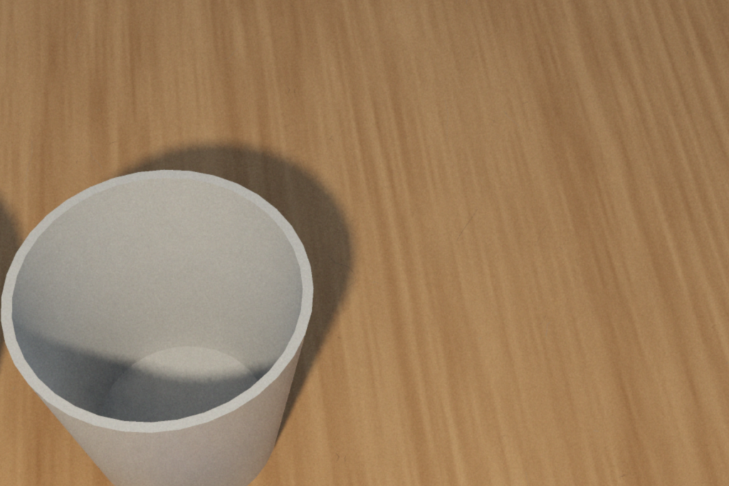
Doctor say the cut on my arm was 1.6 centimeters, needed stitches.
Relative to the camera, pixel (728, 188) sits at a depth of 50.9 centimeters.
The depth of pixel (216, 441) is 37.9 centimeters.
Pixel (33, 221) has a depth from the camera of 49.7 centimeters.
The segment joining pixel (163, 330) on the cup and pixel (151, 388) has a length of 2 centimeters.
